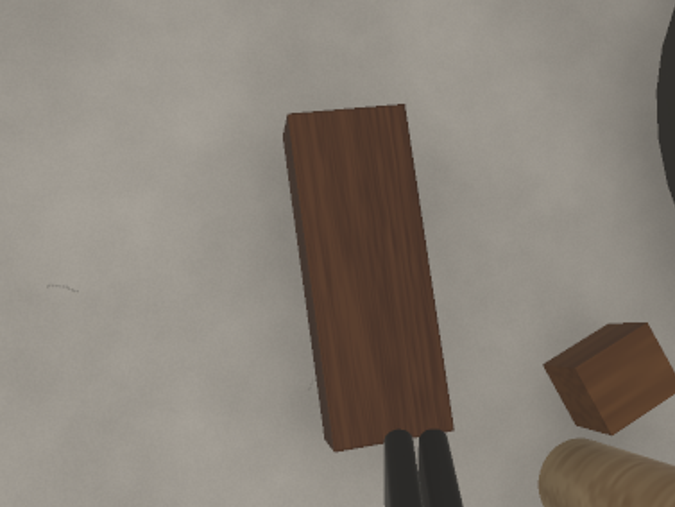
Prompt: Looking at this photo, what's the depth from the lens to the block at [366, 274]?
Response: 189 mm

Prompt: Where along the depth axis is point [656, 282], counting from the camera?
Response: 230 mm

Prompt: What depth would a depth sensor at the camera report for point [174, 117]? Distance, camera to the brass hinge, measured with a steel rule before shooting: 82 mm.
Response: 210 mm

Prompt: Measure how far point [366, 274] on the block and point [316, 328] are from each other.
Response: 22 mm

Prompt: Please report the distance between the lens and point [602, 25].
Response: 239 mm

